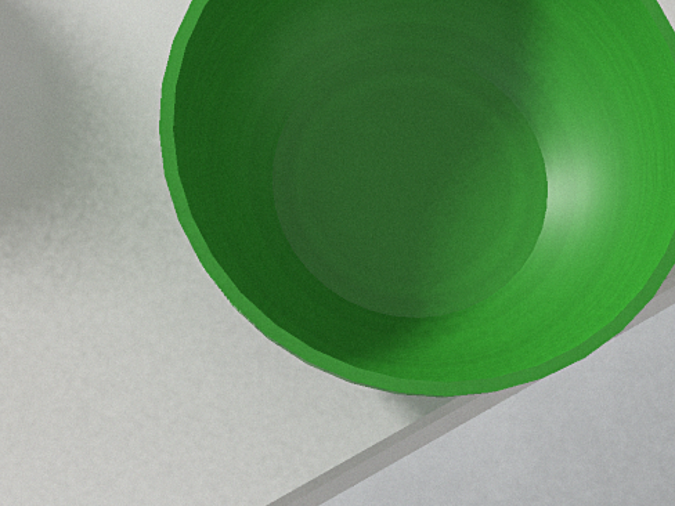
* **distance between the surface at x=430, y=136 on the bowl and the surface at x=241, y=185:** 0.047 m.
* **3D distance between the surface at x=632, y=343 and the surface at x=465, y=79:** 0.702 m.
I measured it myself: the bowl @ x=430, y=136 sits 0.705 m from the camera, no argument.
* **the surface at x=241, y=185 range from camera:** 0.69 m.
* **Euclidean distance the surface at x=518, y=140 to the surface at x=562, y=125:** 0.011 m.
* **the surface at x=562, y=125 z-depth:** 0.704 m.
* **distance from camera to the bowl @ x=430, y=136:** 0.705 m.
